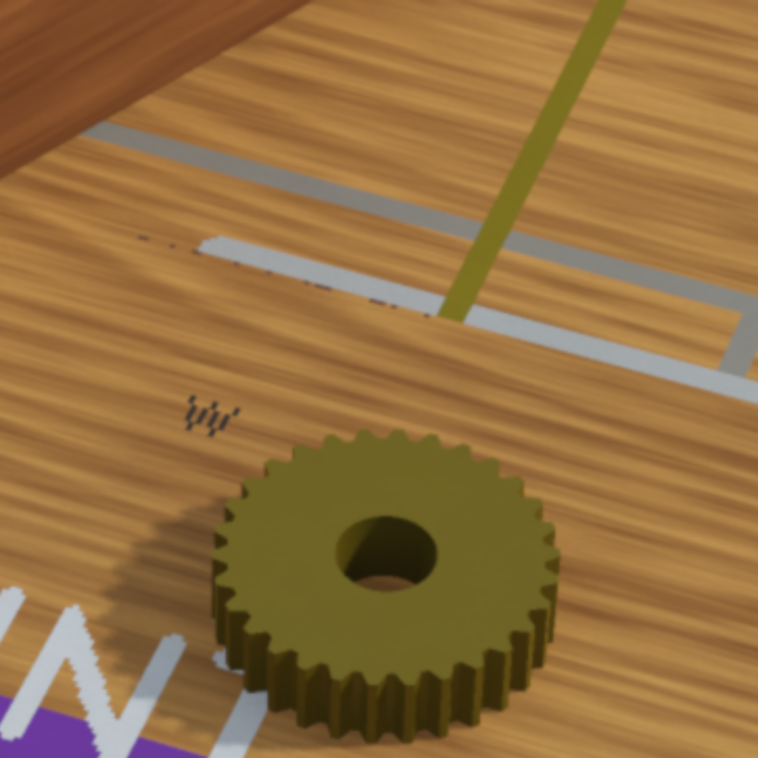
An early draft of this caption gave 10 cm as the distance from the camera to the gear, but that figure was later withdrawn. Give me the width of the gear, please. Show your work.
Distance from the camera ≈ 44.6 cm
Edges: (214, 586), (556, 586)
Span in the image = 556 - 214 = 342 px
Focal length ≈ 4190 px
True span = distance from the camera × span in the image / focal length = 44.6 × 342 / 4190 = 3.6 cm
